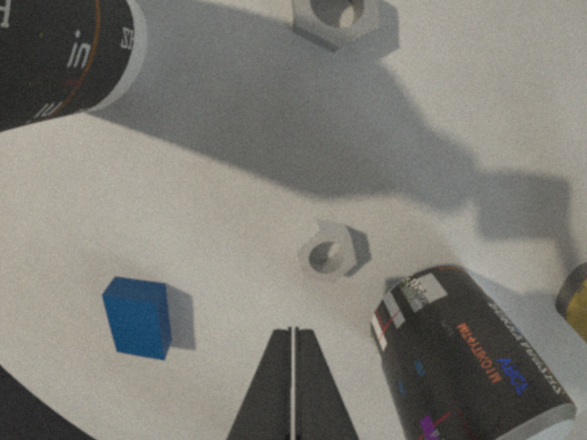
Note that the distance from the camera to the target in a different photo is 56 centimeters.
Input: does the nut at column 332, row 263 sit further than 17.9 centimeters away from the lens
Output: No.
